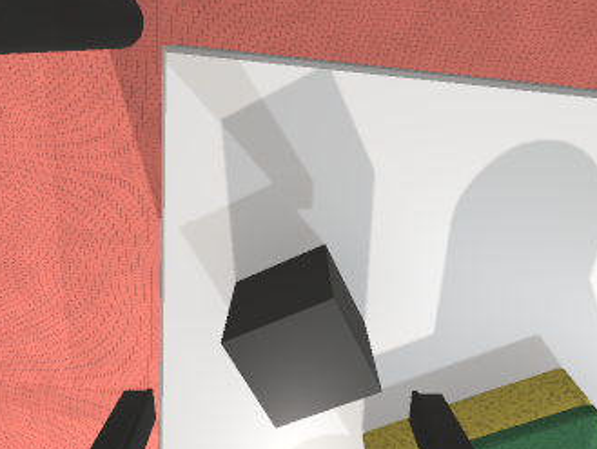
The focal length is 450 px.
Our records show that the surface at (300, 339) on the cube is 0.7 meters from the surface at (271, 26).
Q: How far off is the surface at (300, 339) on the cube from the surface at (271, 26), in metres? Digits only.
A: 0.7
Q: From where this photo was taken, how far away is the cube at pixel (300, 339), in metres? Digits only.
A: 0.151
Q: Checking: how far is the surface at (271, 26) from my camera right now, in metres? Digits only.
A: 0.745
